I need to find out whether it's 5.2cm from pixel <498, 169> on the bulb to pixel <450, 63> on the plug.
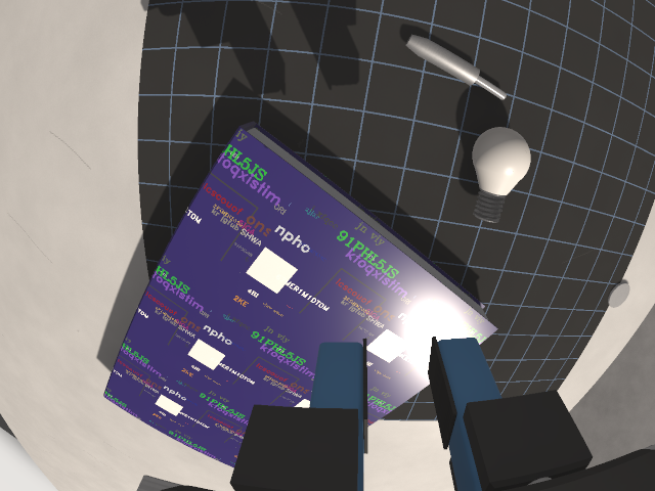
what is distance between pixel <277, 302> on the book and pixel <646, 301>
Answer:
28.3cm
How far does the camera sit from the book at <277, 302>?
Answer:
16.6cm
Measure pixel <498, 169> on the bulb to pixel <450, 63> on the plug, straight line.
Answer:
5.1cm
